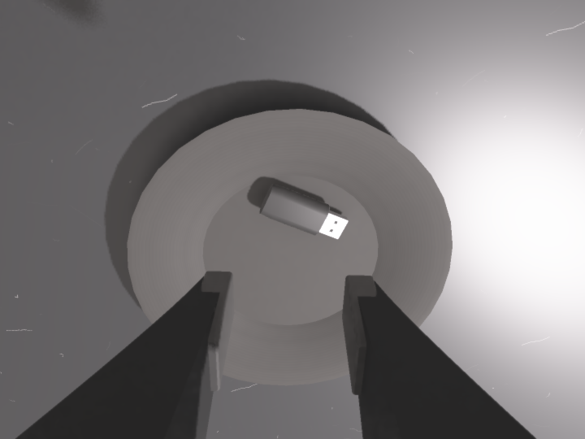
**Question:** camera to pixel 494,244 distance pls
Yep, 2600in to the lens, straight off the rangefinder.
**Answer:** It looks closer to 10.9in, so I'd double-check that 2600in.

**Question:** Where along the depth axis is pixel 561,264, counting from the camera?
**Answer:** 11.3in

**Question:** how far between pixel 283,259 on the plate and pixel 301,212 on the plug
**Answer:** 1.4in

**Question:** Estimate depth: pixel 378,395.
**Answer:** 3.9in

